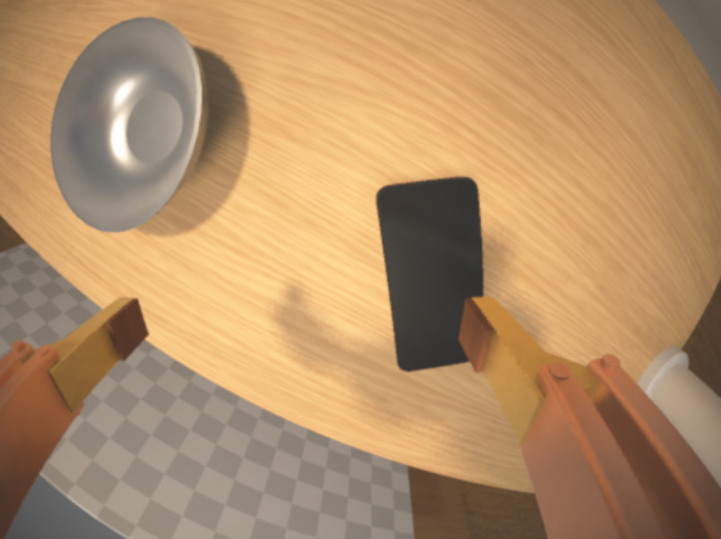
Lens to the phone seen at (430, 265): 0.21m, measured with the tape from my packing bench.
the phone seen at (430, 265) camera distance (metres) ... 0.21
